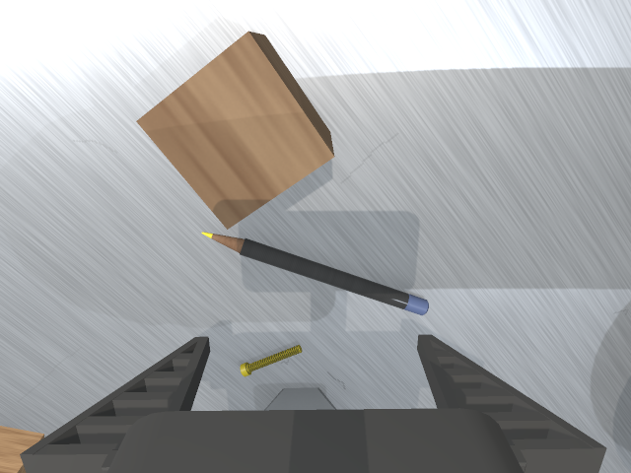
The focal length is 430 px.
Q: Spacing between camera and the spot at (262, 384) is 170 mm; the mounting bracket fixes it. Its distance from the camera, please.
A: 170 mm
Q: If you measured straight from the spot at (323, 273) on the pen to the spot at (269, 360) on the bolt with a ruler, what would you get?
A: roughly 43 mm
